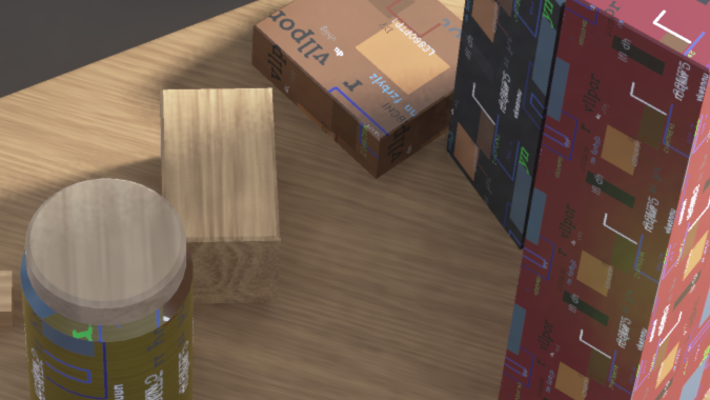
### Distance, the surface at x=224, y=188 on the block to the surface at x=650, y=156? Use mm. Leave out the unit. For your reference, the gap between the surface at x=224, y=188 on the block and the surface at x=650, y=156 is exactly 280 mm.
280

